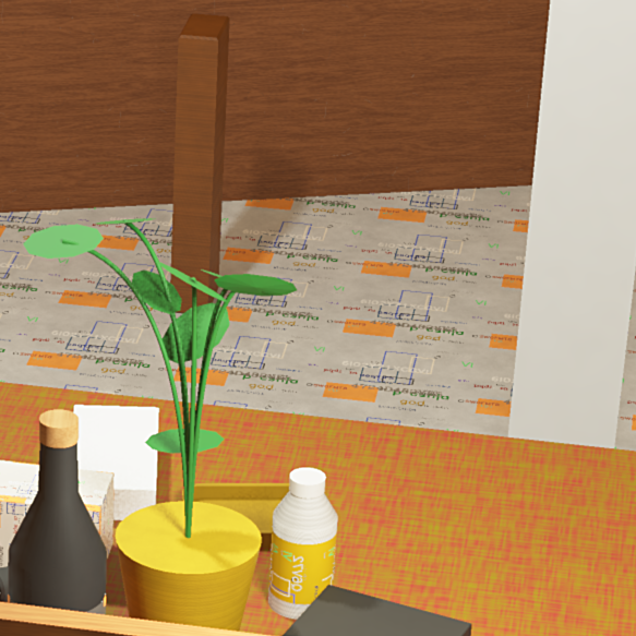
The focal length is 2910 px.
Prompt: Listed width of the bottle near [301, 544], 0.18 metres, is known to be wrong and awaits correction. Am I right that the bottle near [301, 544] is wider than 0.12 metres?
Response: no

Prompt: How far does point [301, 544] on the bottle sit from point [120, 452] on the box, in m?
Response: approximately 0.28 metres

